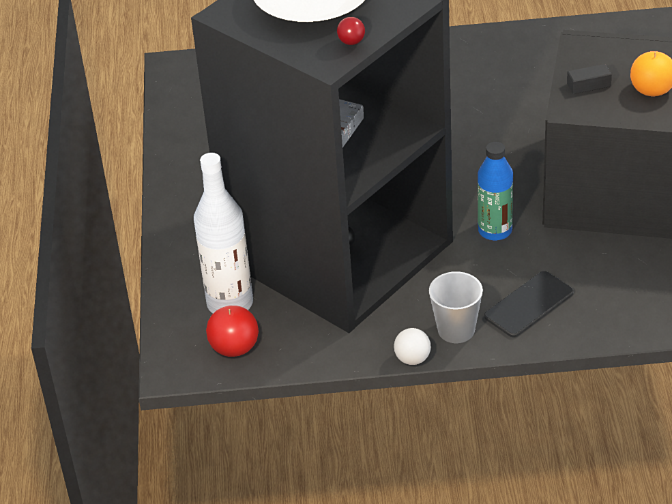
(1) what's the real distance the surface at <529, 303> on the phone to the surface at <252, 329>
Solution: 0.44 metres
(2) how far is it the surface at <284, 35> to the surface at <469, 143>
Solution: 0.66 metres
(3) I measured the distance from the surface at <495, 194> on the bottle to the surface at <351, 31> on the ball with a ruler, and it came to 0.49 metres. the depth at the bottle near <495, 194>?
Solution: 2.85 metres
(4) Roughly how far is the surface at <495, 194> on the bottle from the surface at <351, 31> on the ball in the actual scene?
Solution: 0.49 metres
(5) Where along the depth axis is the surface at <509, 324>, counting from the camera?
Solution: 2.77 metres
